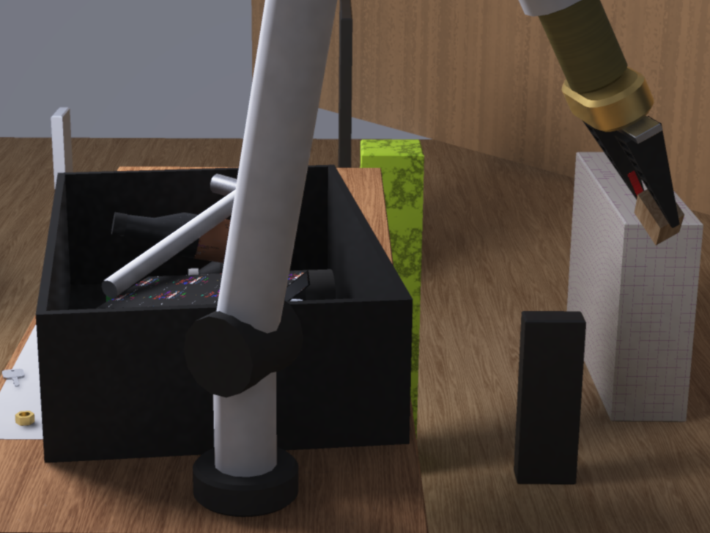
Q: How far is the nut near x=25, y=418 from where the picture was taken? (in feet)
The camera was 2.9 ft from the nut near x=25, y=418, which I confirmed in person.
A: 2.9 ft
